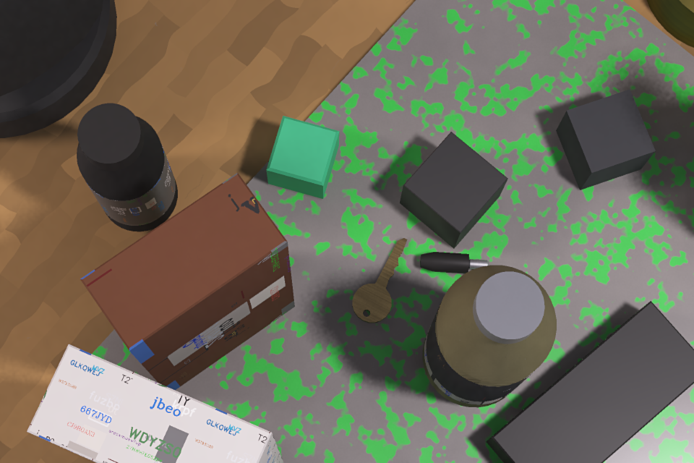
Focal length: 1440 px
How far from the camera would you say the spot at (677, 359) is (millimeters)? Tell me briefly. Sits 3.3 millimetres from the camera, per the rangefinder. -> That 3.3 millimetres doesn't fit this picture. I'd estimate 752 millimetres.
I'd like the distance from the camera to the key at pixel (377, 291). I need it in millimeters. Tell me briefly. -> 783 millimetres, roughly.
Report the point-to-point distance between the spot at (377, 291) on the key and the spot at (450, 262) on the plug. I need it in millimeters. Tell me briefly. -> ~42 millimetres
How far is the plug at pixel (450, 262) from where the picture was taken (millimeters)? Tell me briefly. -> Looks like 779 millimetres.
